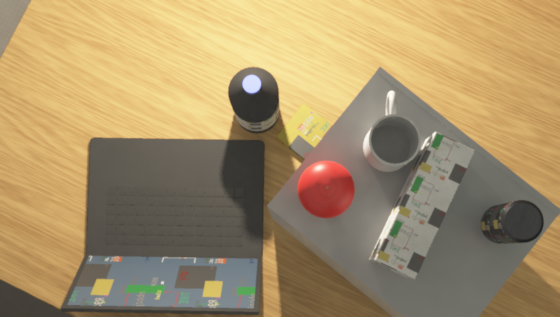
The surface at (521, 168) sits 188.2 cm from the camera.
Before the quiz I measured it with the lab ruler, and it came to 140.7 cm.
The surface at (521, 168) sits 140.7 cm from the camera.
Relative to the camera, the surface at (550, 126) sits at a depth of 141.3 cm.
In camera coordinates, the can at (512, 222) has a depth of 88.9 cm.
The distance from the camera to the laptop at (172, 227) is 139.2 cm.
